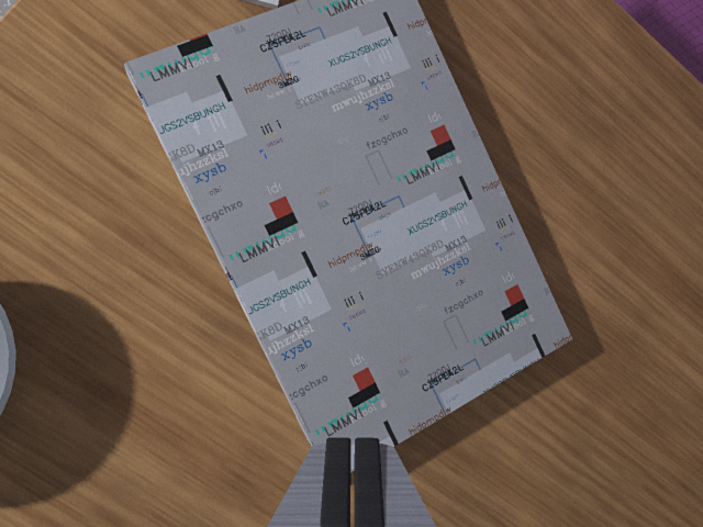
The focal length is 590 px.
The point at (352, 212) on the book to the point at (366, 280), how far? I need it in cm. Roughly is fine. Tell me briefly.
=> Looks like 4 centimetres.
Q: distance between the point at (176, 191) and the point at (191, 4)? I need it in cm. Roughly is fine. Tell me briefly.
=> 11 centimetres or so.
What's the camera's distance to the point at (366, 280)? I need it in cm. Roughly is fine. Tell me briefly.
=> 33 centimetres, roughly.
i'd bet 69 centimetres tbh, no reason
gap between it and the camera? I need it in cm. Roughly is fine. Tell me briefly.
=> Depth: 33 centimetres.
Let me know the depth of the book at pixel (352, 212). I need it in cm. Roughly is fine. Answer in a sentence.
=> That's 33 centimetres.
